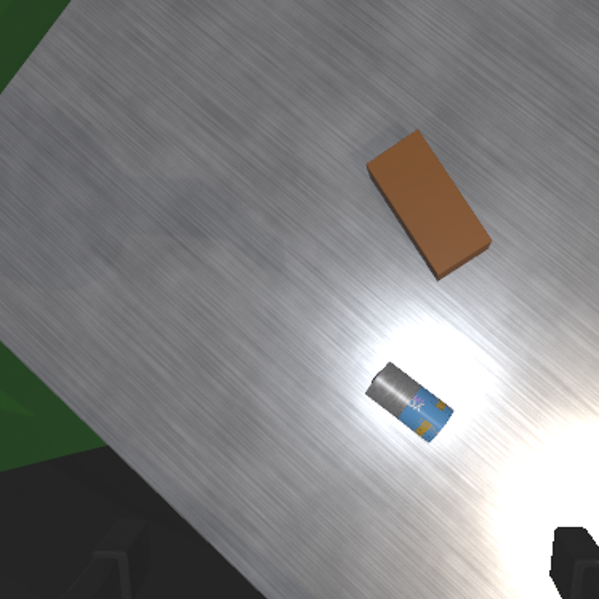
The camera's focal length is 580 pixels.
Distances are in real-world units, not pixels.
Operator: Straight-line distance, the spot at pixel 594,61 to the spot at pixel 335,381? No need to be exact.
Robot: 0.26 meters
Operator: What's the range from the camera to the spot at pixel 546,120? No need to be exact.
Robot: 0.37 meters
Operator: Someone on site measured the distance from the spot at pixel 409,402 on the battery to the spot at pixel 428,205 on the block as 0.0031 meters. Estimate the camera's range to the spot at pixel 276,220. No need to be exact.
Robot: 0.4 meters
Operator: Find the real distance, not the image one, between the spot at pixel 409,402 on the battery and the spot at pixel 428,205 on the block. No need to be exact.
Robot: Roughly 0.12 meters. The 0.0031 meters figure must have the wrong number or unit.
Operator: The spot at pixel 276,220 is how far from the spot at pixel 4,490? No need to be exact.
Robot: 0.69 meters
